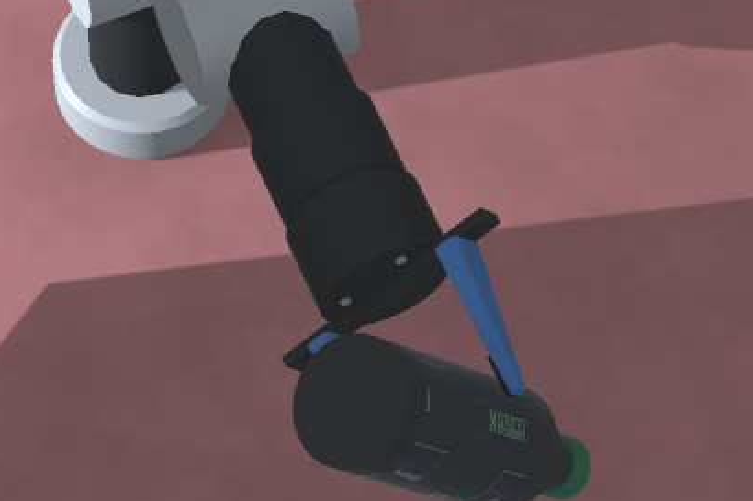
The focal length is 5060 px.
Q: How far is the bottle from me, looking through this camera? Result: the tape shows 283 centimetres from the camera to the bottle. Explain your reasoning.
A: Depth = 283.0 cm (as stated)
So the depth is 283.0 cm.
